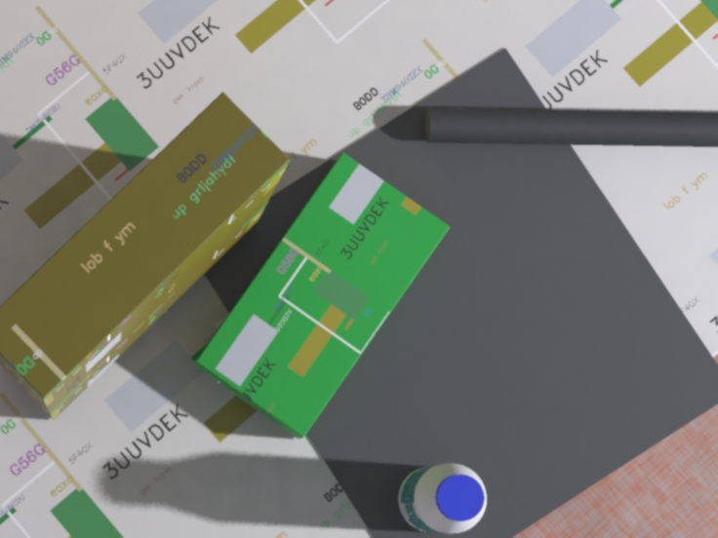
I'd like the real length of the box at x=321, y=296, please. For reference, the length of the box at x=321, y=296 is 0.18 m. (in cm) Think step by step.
Actual span = 18.0 cm (your figure)
Answer: 18.0 cm
